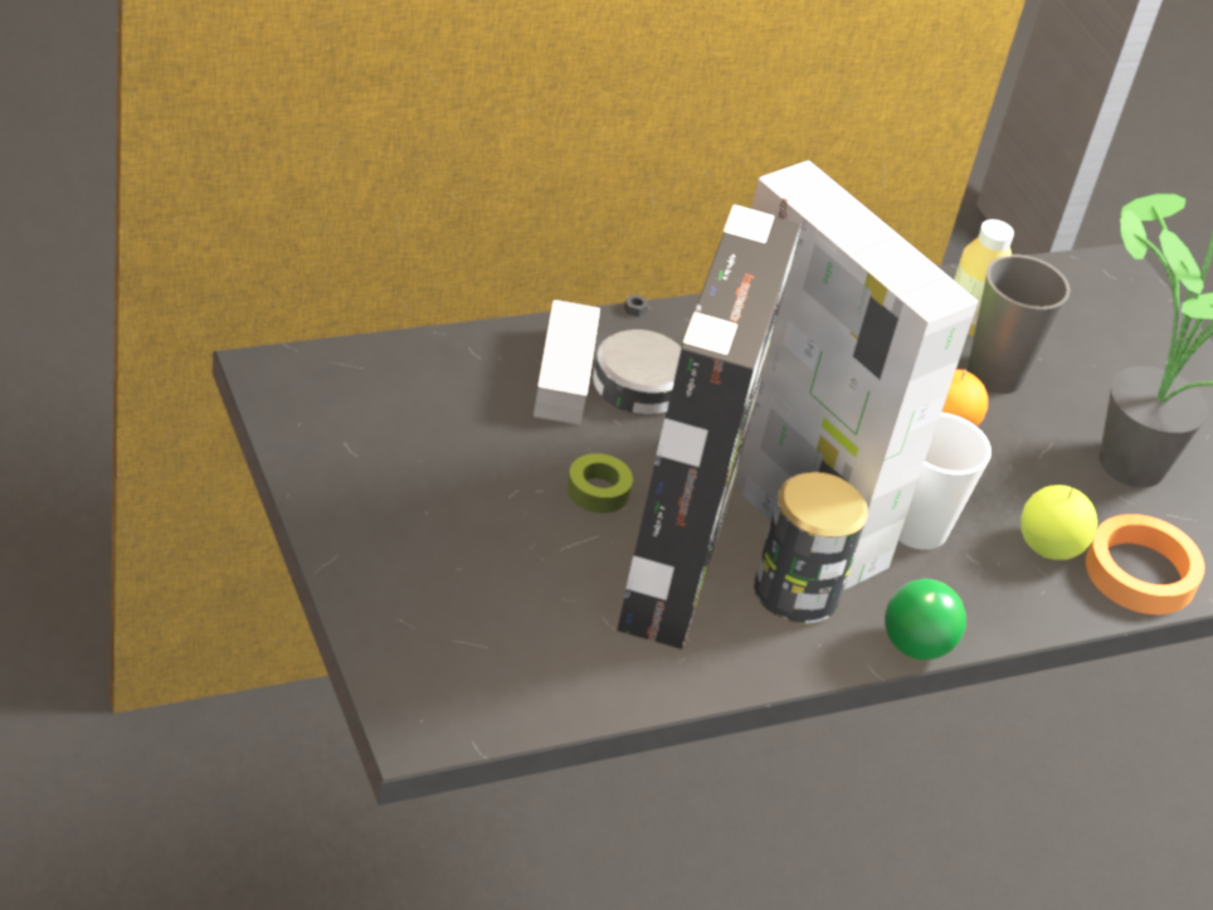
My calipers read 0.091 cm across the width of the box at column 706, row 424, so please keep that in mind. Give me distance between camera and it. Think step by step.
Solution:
0.091 cm can't be right, so I'll go by the picture.
True size ~ 6.2 cm
Endpoints: (665, 416), (746, 437)
Size in the image = sqrt((746 - 665)**2 + (437 - 416)**2) = 84 px
Focal length ~ 2310 px
Distance = focal length * true size / size in the image = 2310 * 6.2 / 84 = 170.5 cm
